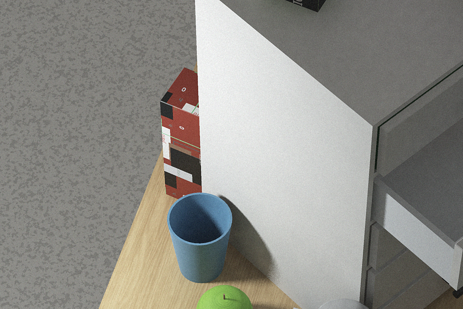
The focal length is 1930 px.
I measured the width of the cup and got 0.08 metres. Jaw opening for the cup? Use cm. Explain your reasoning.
Real size ≈ 8.0 cm (as stated)
No estimate is needed, so the answer is 8.0 cm.
